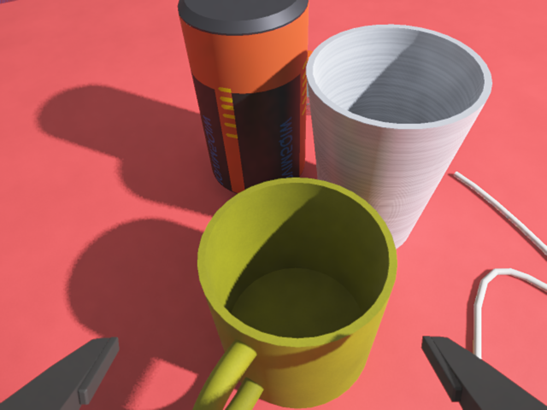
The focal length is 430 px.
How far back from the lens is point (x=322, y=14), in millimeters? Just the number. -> 442
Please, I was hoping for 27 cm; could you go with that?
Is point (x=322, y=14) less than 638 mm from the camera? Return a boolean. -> true
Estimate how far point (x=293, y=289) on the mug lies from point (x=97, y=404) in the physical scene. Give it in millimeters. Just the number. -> 112
